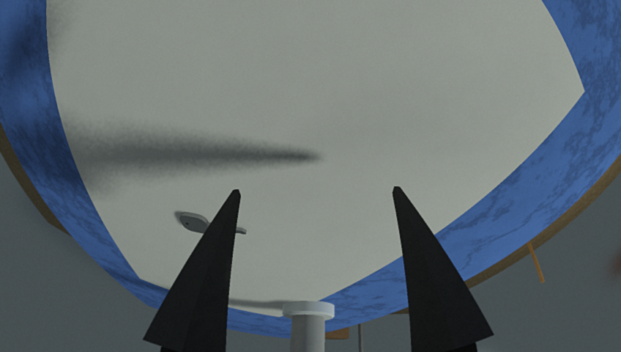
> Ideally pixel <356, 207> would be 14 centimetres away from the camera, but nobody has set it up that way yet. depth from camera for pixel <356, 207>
approximately 15.8 centimetres
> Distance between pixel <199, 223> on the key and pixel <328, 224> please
approximately 10.4 centimetres
